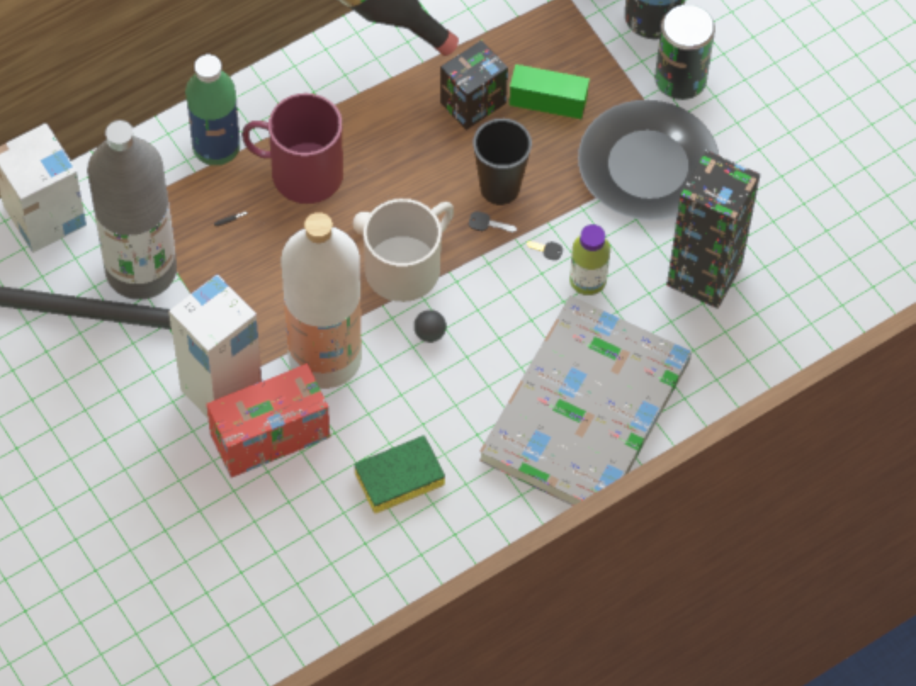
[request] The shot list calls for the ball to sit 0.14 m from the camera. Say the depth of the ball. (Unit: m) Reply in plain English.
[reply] The distance from the camera to the ball is 3.52 m.
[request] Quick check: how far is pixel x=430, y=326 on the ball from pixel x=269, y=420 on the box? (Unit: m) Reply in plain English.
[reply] The straight-line distance between pixel x=430, y=326 on the ball and pixel x=269, y=420 on the box is 0.24 m.
